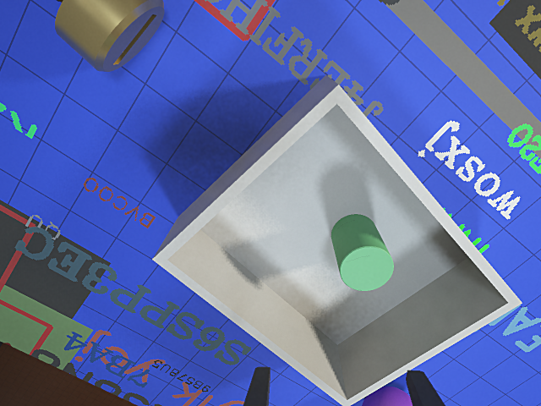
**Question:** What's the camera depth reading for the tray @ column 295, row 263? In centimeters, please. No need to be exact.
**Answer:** 20

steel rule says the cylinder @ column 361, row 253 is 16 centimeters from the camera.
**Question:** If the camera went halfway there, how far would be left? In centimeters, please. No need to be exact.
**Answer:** 8

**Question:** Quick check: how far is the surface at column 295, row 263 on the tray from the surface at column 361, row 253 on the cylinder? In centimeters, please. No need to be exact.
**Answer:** 5

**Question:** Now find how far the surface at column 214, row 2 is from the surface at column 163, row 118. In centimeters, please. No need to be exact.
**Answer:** 6

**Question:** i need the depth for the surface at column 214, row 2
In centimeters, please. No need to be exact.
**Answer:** 15

